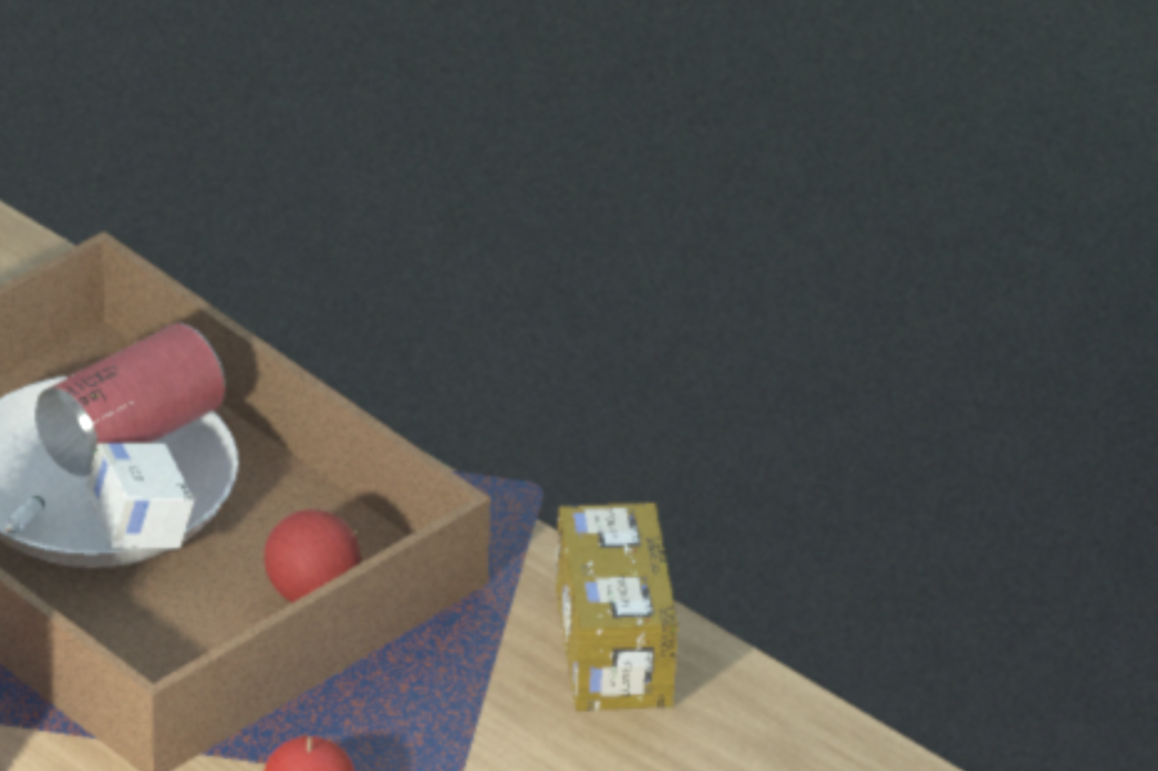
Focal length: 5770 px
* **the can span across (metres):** 0.06
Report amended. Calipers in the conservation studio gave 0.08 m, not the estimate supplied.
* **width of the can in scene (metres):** 0.08
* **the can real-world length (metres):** 0.17
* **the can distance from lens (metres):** 4.87
